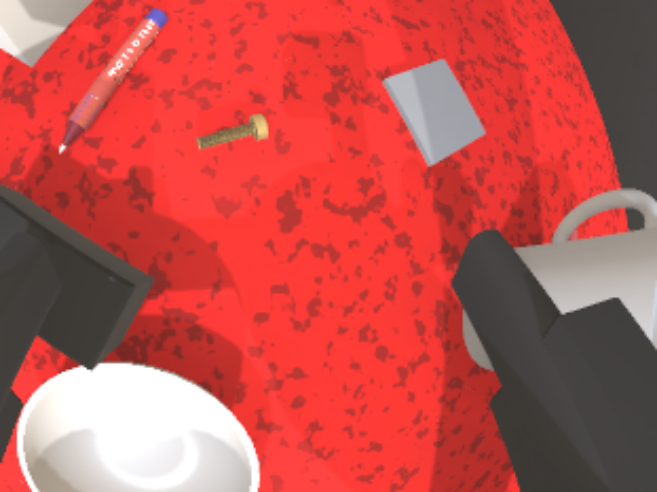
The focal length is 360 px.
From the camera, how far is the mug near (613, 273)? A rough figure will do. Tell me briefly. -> Roughly 4 inches from the viewpoint.
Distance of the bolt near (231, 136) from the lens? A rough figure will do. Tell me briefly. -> 6 inches or so.
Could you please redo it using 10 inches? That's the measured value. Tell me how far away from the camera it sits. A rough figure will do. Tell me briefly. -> 10 inches.
